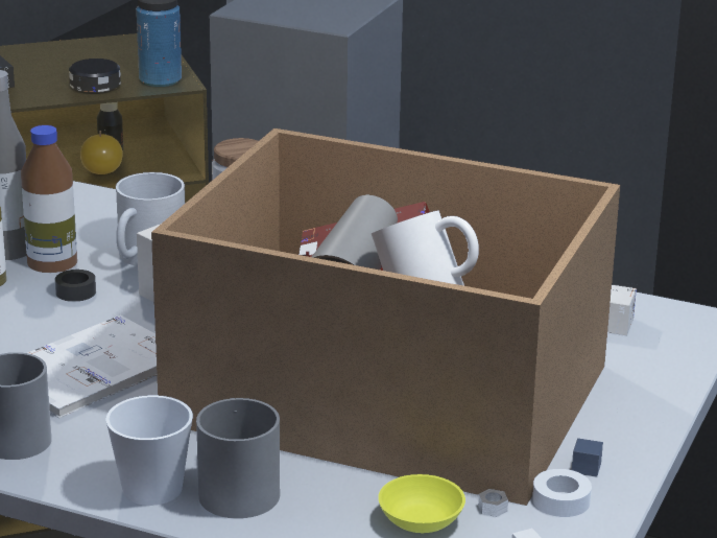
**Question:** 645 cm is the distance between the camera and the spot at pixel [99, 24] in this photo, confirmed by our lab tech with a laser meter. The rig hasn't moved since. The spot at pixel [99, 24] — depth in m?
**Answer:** 6.45

